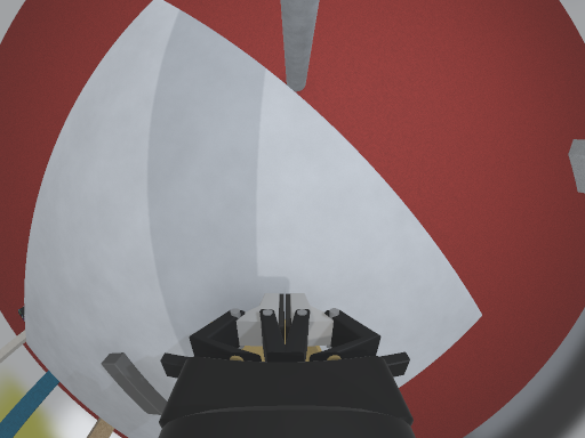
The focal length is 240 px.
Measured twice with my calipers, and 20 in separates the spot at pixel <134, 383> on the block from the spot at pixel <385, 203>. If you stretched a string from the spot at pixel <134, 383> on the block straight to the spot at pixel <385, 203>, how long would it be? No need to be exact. The direct distance between the spot at pixel <134, 383> on the block and the spot at pixel <385, 203> works out to 20 in.
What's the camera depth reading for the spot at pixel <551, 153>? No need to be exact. The spot at pixel <551, 153> has a depth from the camera of 54 in.
